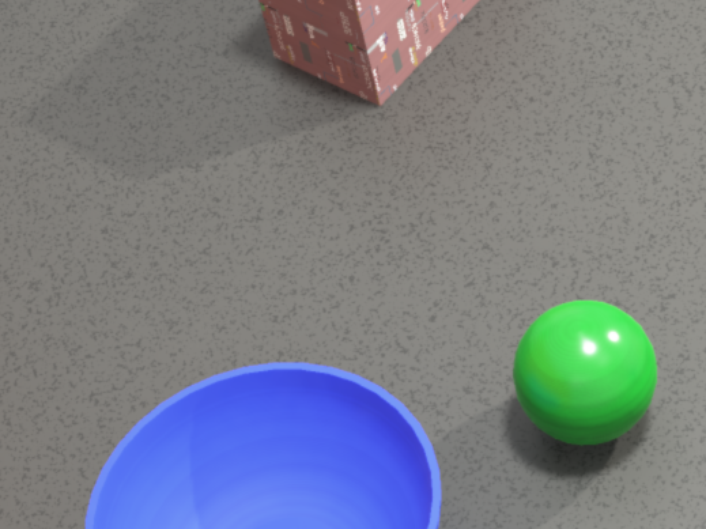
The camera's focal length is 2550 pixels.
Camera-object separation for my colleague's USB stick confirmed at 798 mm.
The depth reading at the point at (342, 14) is 1114 mm.
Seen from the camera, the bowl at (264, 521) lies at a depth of 1014 mm.
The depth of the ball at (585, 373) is 975 mm.
